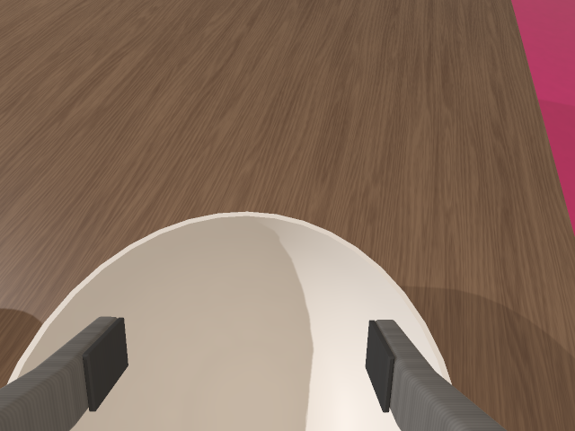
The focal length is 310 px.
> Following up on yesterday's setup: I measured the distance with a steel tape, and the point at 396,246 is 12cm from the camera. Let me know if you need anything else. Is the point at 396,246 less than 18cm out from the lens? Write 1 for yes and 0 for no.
1
